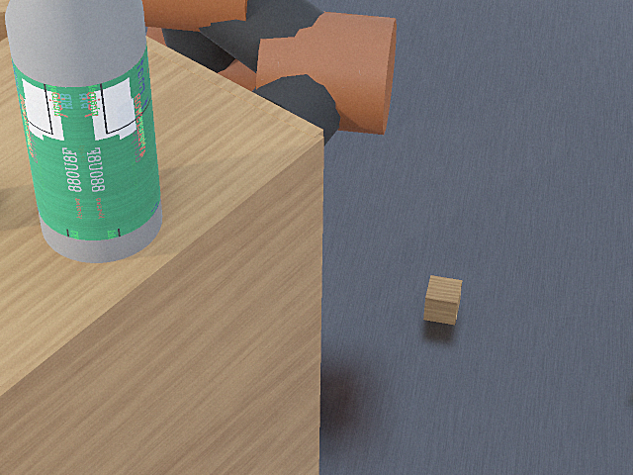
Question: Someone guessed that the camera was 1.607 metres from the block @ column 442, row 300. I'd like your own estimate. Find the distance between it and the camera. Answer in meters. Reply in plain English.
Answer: Somewhere near 1.336 metres.

